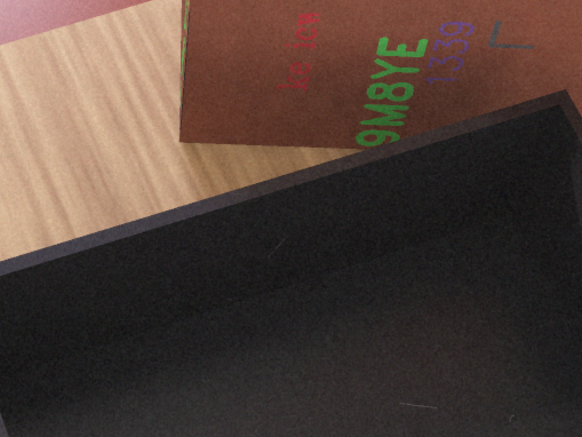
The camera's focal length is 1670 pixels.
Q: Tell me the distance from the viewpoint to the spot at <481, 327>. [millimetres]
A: 504mm
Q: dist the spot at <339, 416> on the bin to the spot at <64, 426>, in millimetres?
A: 80mm
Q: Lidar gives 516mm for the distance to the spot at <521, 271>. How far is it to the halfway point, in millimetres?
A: 258mm
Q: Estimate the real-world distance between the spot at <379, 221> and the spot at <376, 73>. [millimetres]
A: 44mm
